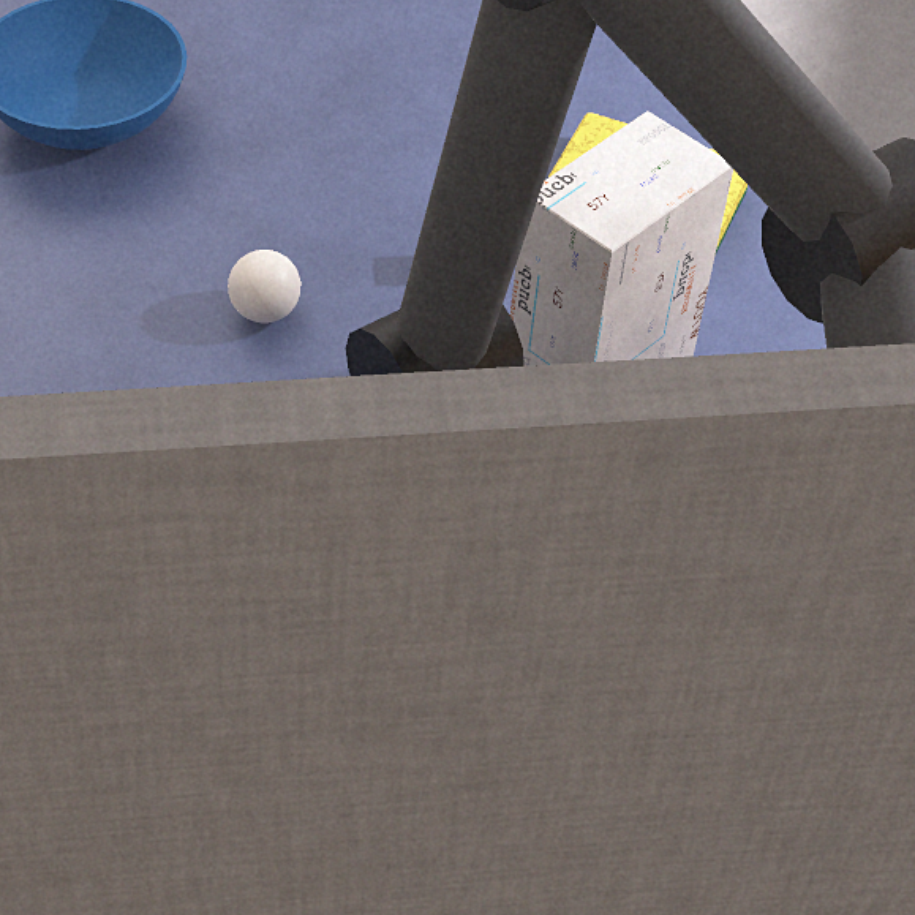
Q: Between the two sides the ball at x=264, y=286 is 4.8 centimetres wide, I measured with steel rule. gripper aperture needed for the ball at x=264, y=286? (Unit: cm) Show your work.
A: Actual size ≈ 4.8 cm (from the question)
There's nothing to calculate: the width is 4.8 cm.
